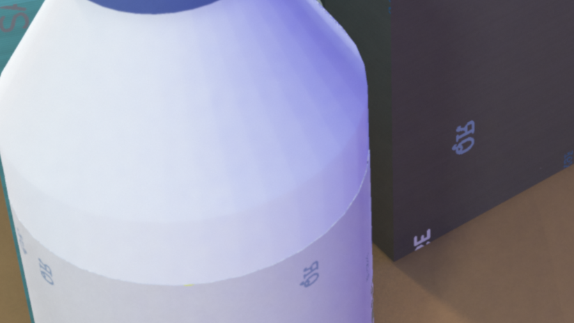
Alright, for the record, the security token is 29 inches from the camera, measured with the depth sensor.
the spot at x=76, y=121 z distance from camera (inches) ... 10.2
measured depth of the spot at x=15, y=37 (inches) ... 12.2
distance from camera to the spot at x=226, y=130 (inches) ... 10.1
